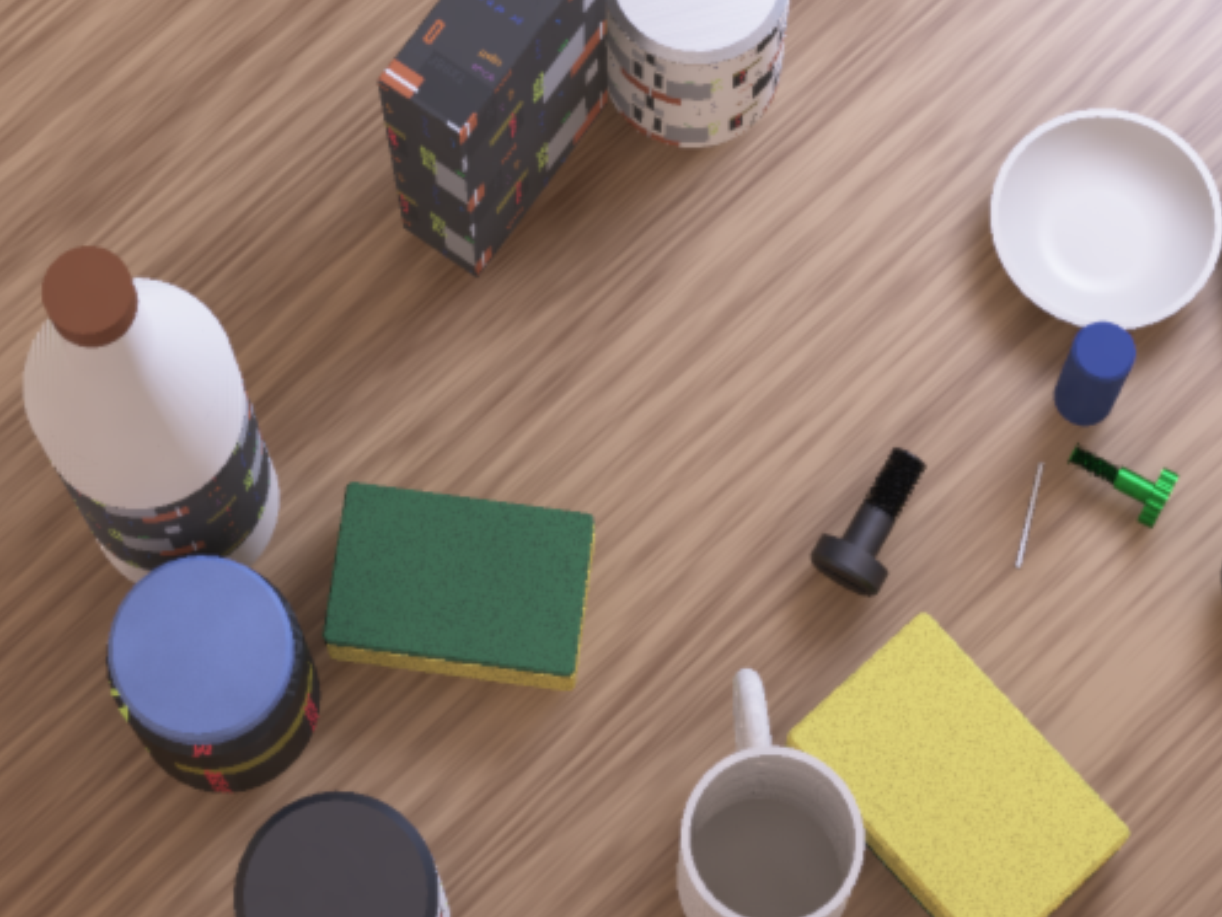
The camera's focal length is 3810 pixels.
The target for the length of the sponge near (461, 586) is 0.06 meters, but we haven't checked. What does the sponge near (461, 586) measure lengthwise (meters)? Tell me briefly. The true length of the sponge near (461, 586), not its pixel size, is 0.1 meters.
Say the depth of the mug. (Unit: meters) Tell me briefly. The camera is separated from the mug by 1.47 meters.
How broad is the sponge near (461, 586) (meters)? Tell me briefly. The width across the sponge near (461, 586) works out to 0.07 meters.
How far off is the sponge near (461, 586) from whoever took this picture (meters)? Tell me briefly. The sponge near (461, 586) is at a depth of 1.47 meters.
